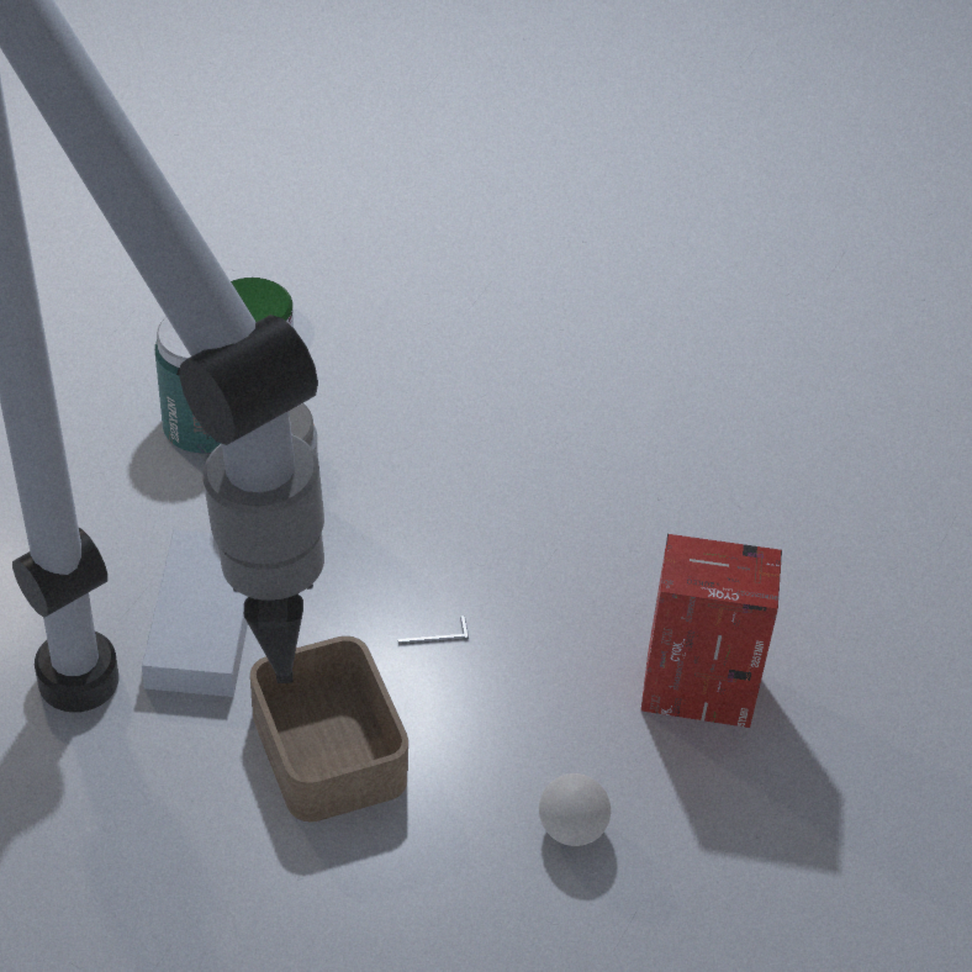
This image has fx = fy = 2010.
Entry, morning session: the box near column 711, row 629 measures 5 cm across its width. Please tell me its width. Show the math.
Actual size = 5.0 cm (as stated)
Answer: 5.0 cm
